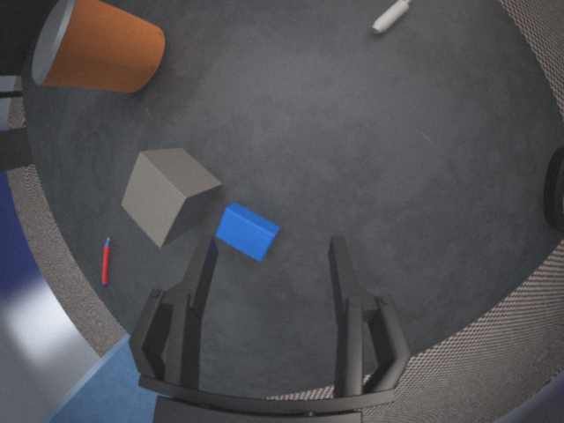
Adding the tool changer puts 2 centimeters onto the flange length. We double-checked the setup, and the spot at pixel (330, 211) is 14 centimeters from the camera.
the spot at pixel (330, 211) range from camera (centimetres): 14
